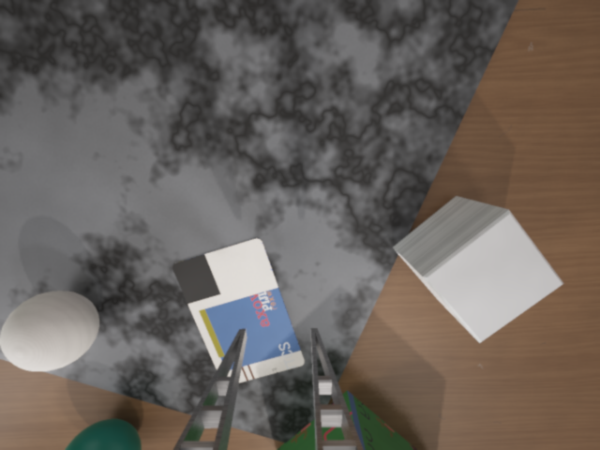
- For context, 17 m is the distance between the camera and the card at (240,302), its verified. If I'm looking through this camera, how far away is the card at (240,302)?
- About 17.4 centimetres, going by the photo. Is 17 m a typo?
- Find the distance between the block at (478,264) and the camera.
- Approx. 12.4 centimetres
